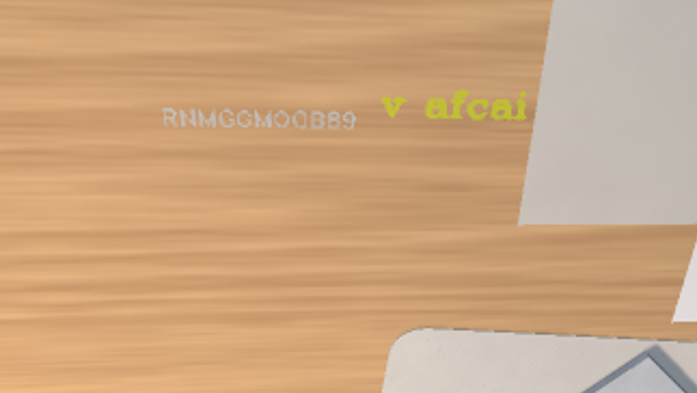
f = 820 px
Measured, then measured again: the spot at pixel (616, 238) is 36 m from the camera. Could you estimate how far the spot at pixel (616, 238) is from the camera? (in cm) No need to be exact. I think there's been a mix-up: it looks like 36 cm, not 36 m.
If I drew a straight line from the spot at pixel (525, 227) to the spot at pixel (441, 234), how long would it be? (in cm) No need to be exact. Somewhere around 4 cm.
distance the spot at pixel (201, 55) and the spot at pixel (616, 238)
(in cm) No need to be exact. ~19 cm
